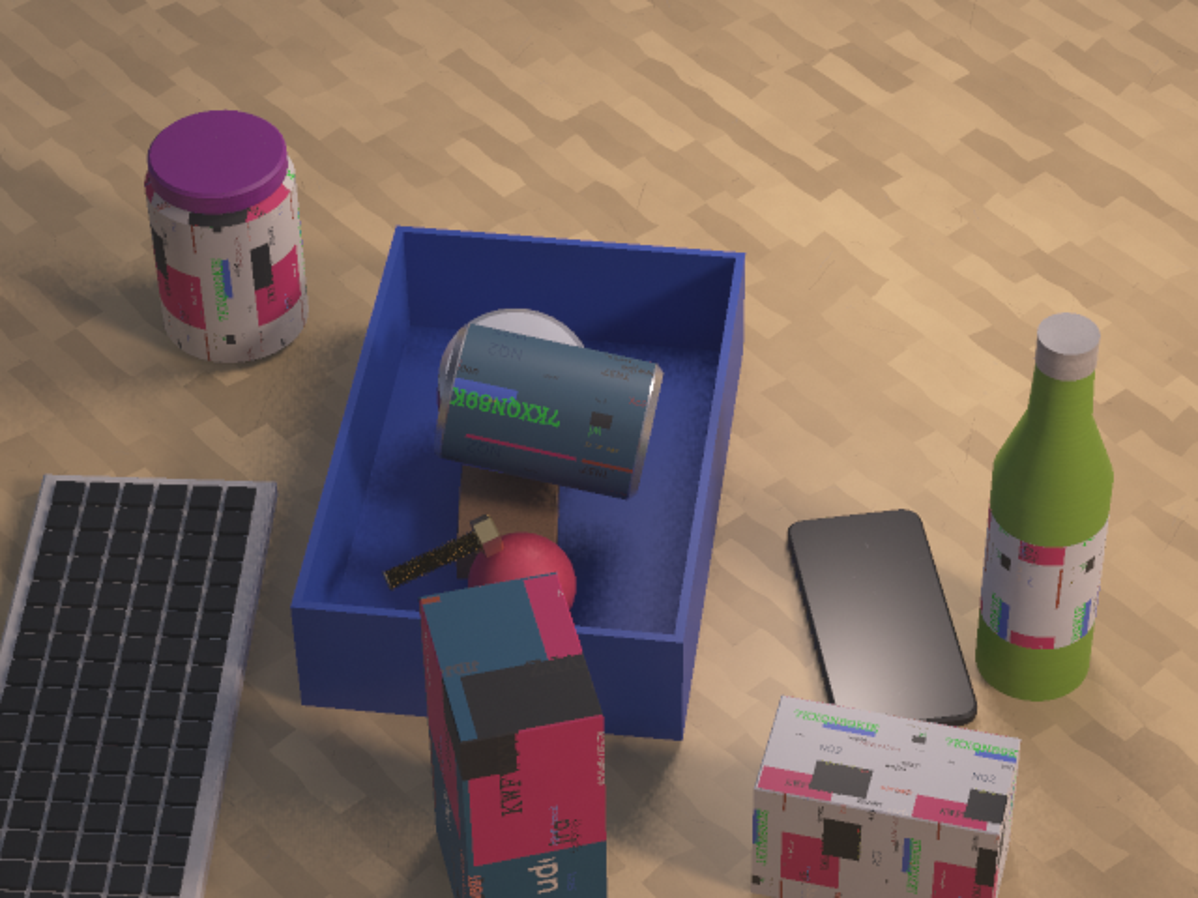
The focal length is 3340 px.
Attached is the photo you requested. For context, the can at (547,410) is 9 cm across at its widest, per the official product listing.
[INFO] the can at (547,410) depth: 215 cm
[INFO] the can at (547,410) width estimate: 9 cm
